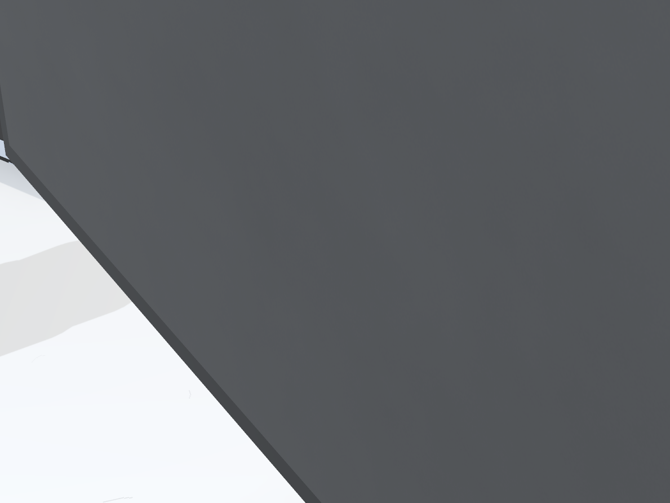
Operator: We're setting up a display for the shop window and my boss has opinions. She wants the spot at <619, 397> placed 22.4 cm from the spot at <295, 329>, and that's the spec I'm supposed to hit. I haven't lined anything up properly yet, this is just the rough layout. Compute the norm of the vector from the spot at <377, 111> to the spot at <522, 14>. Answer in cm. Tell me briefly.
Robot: About 8 centimeters.
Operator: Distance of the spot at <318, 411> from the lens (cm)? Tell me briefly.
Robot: Depth: 53.1 centimeters.
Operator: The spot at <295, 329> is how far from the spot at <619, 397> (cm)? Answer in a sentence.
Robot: I'd say 17.3 centimeters.
